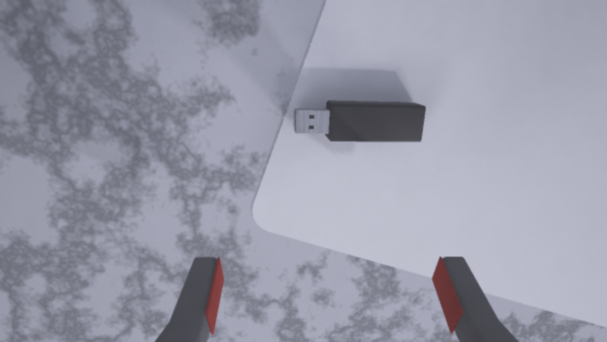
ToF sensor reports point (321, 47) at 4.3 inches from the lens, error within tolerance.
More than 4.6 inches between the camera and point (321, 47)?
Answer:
no
